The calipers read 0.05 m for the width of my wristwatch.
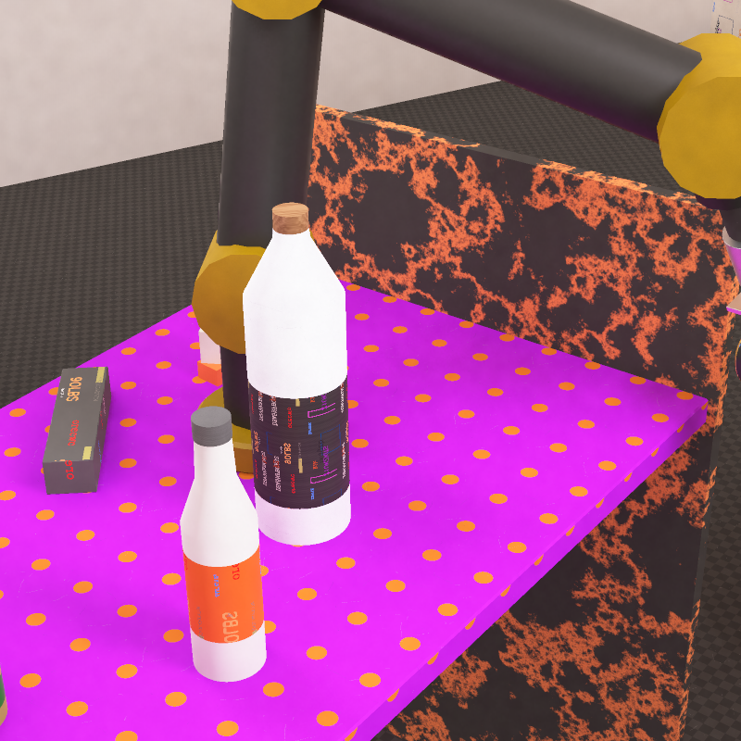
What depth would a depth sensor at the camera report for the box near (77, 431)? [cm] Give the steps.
Actual size ~ 5.5 cm
Edges: (50, 426), (104, 434)
Size in the image = sqrt((104 - 50)**2 + (434 - 426)**2) = 55 px
Focal length ~ 1470 px
Depth = focal length * actual size / size in the image = 1470 * 5.5 / 55 = 147.0 cm
